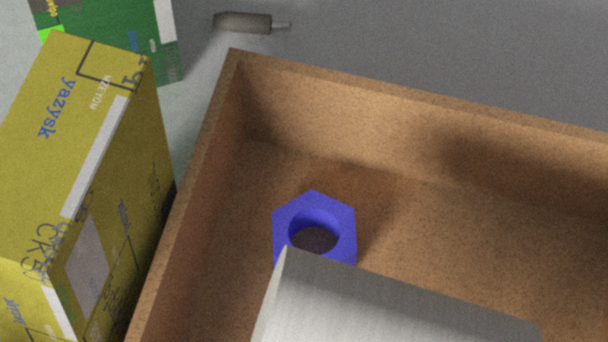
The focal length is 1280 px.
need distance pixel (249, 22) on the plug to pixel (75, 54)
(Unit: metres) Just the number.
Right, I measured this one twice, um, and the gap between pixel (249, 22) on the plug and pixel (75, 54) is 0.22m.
0.22
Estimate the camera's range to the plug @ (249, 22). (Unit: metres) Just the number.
0.712
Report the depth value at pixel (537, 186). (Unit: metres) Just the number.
0.646
